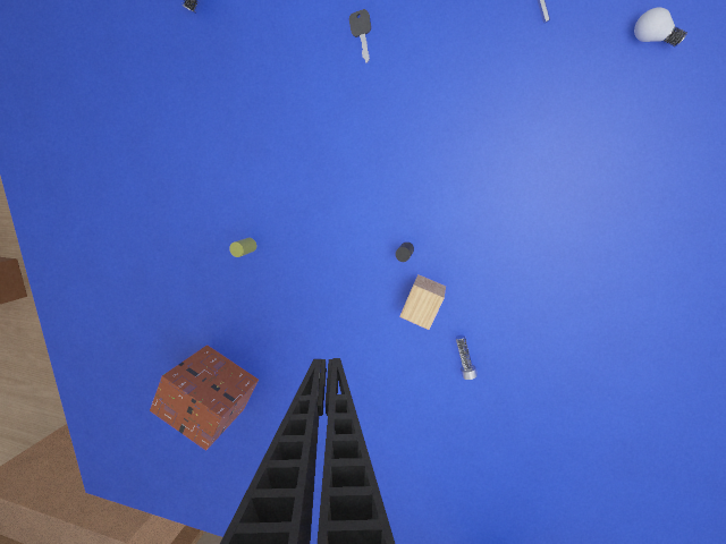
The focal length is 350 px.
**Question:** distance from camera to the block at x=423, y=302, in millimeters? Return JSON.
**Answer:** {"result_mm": 386}

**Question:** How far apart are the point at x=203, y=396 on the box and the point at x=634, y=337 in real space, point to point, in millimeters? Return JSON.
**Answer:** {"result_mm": 518}

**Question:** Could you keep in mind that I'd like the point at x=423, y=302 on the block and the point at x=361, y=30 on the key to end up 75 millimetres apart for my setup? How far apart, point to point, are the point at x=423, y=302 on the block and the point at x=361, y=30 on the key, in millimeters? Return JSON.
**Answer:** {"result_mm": 292}

